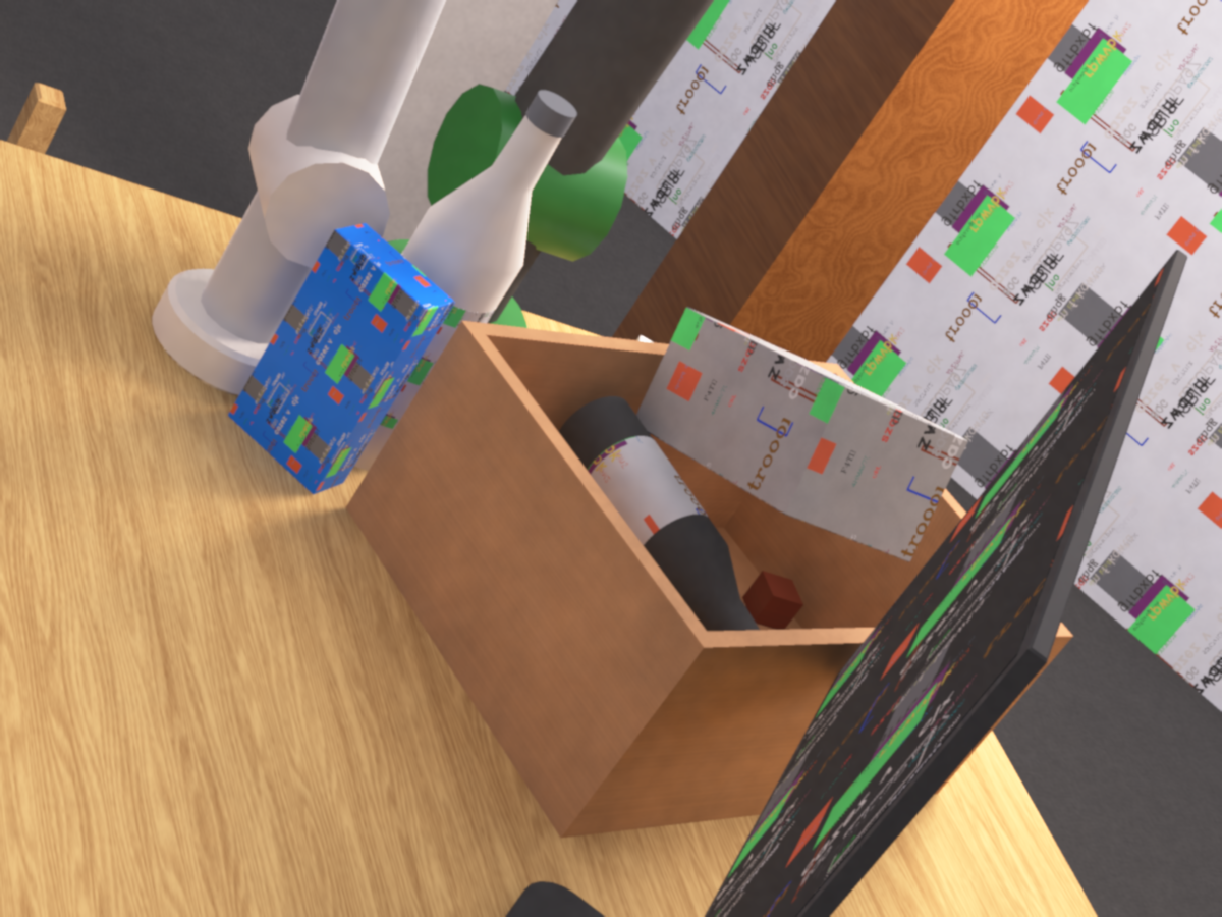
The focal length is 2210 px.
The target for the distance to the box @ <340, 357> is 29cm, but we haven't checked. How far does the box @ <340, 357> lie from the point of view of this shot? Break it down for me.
Real size ≈ 9.3 cm
Endpoints: (281, 323), (397, 395)
Size in the image = √((397 - 281)² + (395 - 323)²) = 137 px
Distance from the camera = focal length · real size / size in the image = 2210 · 9.3 / 137 = 150.0 cm
